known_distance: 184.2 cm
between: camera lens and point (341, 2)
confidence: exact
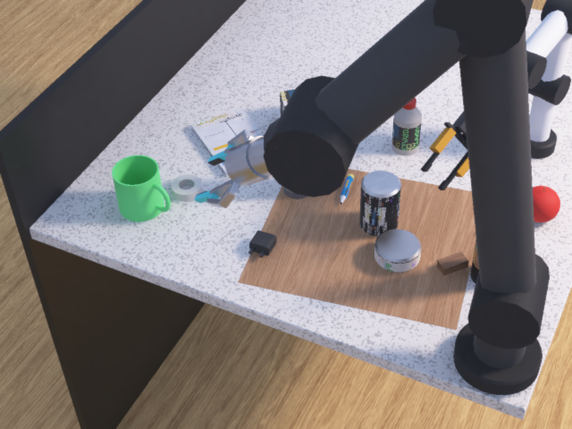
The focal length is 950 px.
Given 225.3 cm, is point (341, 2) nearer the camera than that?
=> yes
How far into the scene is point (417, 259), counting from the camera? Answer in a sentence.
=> The depth is 133.1 cm.
